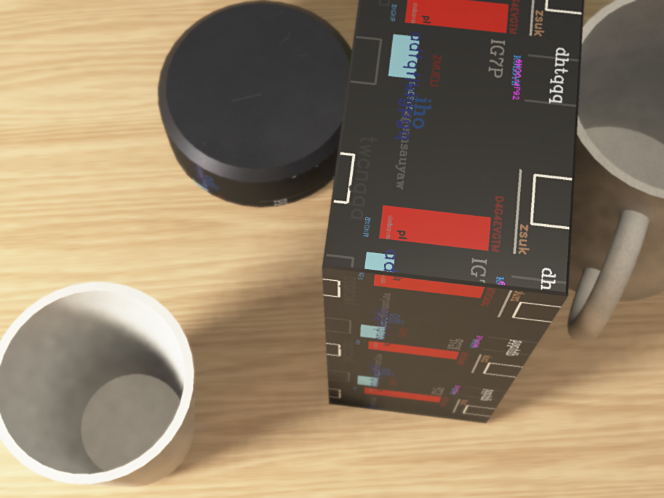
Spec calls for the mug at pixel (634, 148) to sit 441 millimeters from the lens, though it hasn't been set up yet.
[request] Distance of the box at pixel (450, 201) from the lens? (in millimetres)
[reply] That's 287 mm.
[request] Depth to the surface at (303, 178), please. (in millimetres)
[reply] Its depth is about 446 mm.
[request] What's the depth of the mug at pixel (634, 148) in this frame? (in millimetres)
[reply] 473 mm.
